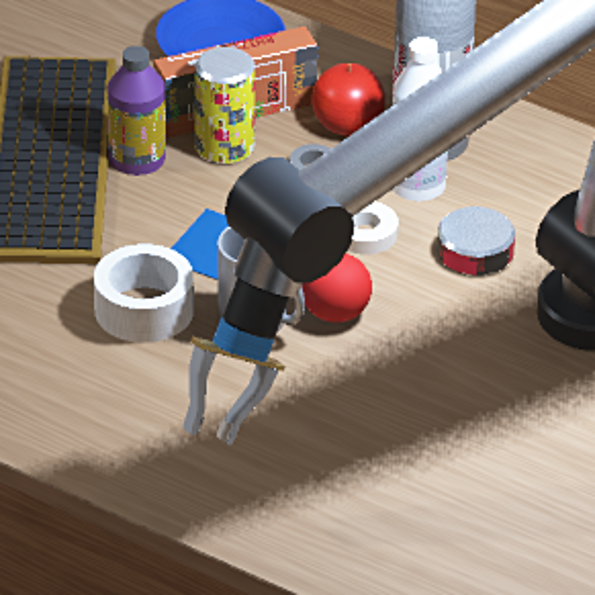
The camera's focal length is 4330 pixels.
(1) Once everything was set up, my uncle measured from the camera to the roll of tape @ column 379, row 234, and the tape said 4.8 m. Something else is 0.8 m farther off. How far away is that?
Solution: It works out to 5.6 m.
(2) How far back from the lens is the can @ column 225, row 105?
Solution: The camera is 4.9 m from the can @ column 225, row 105.
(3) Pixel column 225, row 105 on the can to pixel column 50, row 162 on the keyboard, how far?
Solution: Straight line: 0.2 m.
